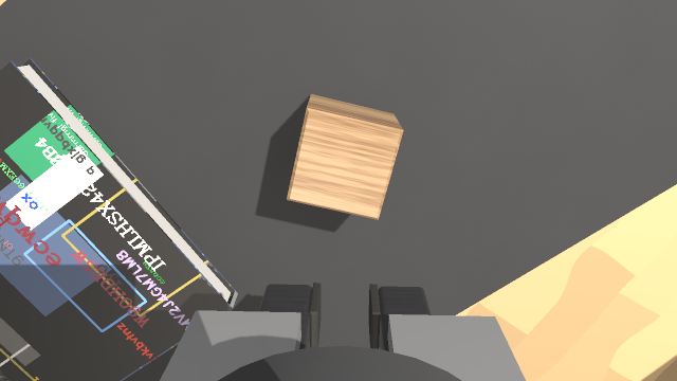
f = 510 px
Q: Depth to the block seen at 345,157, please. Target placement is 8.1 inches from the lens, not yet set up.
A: 7.2 inches
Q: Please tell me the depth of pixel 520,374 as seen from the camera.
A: 3.5 inches
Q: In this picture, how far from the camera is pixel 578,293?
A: 9.5 inches
